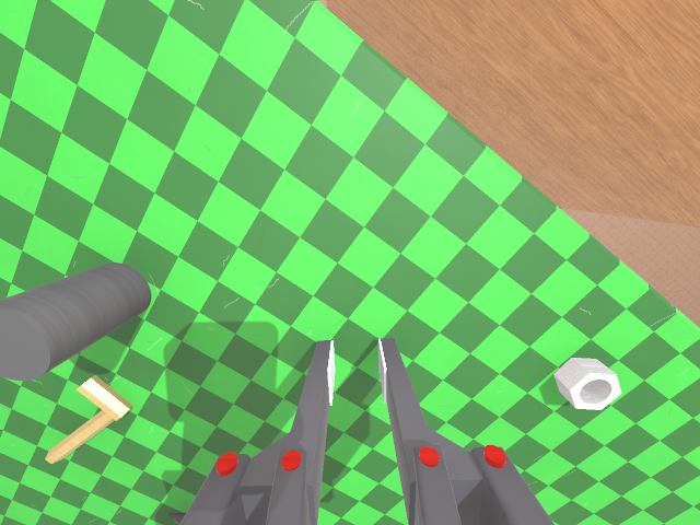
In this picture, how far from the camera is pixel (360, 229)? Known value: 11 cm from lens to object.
11 cm

